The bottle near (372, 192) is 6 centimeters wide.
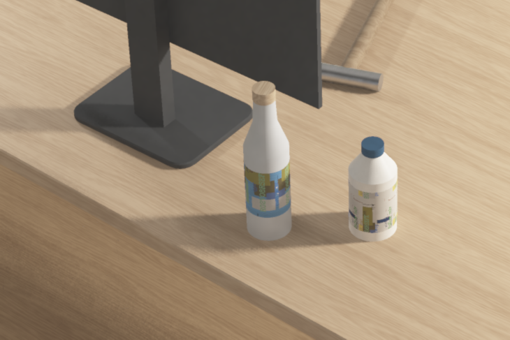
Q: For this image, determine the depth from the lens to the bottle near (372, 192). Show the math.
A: Real span ≈ 6.0 cm (your figure)
Edges: (348, 188), (397, 188)
Apparent span = 397 - 348 = 49 px
Focal length ≈ 2050 px
Distance = focal length * real span / apparent span = 2050 * 6.0 / 49 = 251.0 cm
